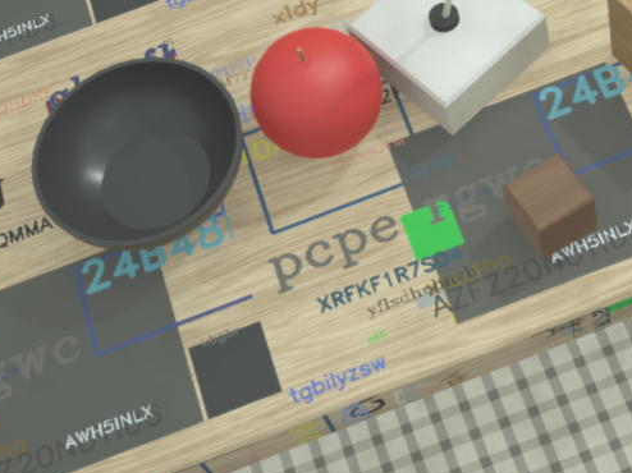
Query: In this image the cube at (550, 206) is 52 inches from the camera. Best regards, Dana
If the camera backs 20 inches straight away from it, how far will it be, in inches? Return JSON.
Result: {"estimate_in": 72}
